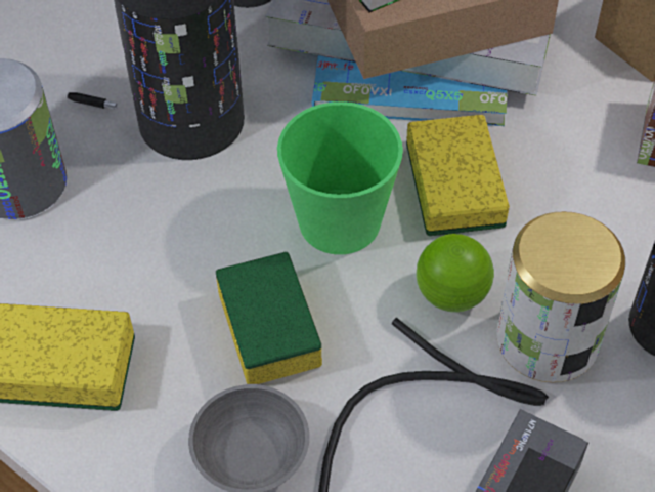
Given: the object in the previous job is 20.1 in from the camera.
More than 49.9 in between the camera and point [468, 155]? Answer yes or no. No
